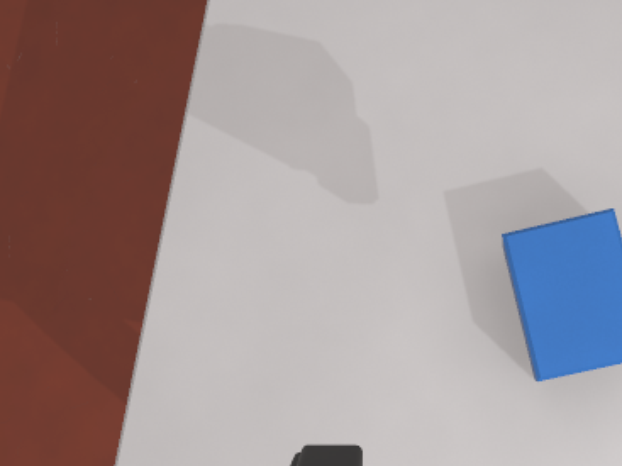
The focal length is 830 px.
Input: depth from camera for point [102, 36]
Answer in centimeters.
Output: 129.7
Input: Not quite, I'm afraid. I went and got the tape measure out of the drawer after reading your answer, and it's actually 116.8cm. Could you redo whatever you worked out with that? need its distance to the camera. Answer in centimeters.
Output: 116.8
